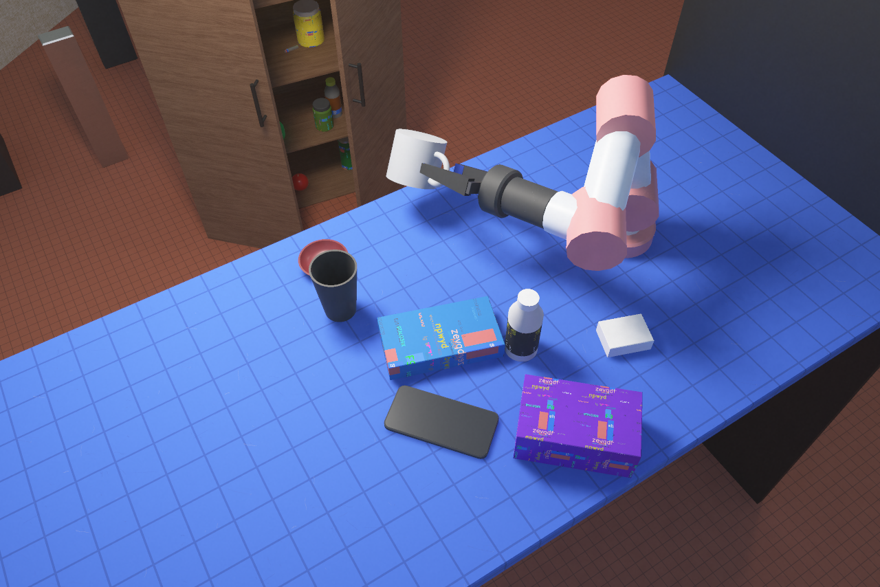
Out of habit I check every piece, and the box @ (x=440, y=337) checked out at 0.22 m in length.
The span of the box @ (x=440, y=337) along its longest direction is 0.22 m.
